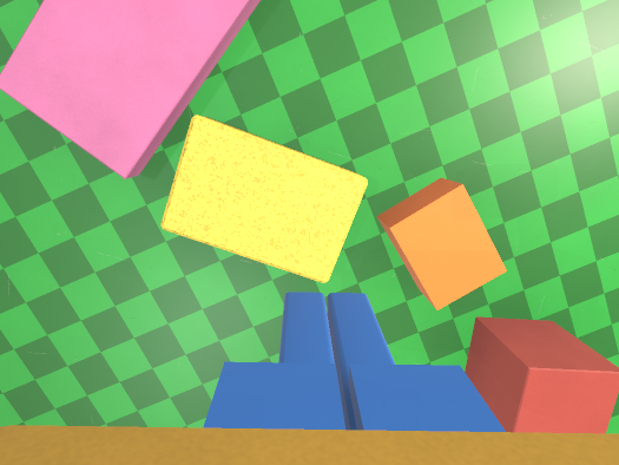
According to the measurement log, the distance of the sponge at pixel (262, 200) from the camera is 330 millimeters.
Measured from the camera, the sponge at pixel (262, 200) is 330 millimeters away.
